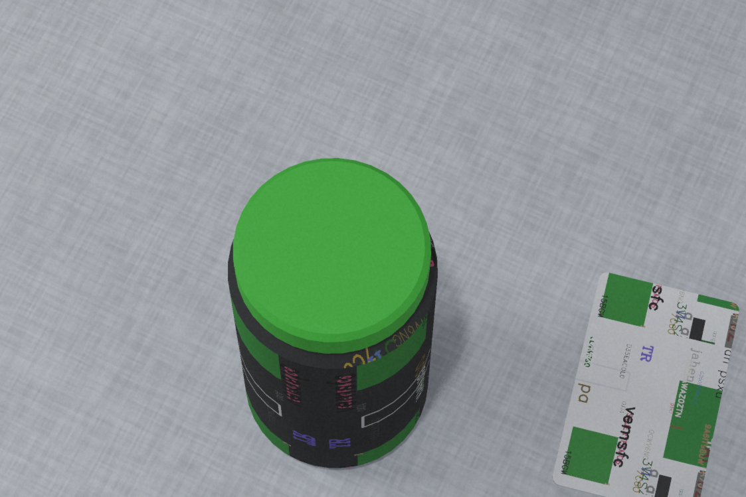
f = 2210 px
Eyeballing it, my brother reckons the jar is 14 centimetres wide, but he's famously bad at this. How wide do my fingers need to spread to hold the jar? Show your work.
Distance: about 70.4 cm
Edges: (233, 313), (434, 313)
Apparent span = 434 - 233 = 201 px
Real span = distance * apparent span / focal length = 70.4 * 201 / 2210 = 6.4 cm
